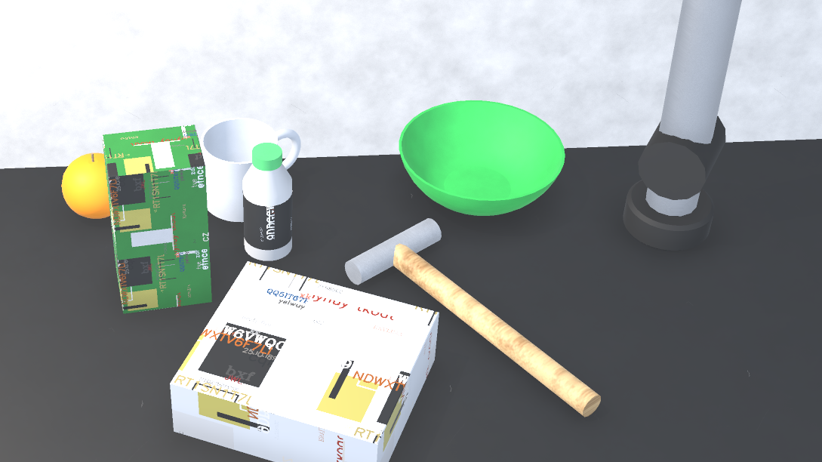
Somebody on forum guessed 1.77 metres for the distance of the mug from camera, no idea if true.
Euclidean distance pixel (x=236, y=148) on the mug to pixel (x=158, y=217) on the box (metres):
0.24
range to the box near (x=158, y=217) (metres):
1.36
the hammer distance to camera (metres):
1.42
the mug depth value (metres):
1.58
